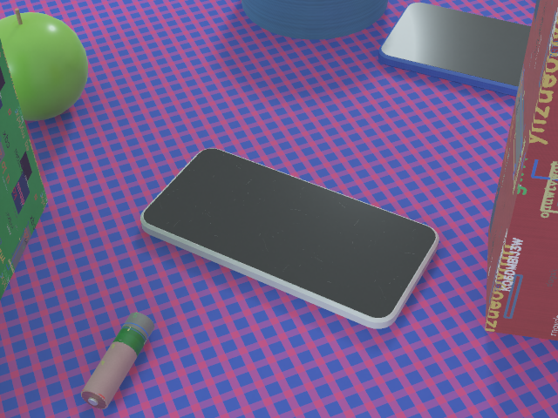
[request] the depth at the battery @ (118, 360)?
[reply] Approximately 424 mm.
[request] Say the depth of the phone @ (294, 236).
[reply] Approximately 487 mm.
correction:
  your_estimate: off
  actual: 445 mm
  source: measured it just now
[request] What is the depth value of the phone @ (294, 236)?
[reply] 445 mm.
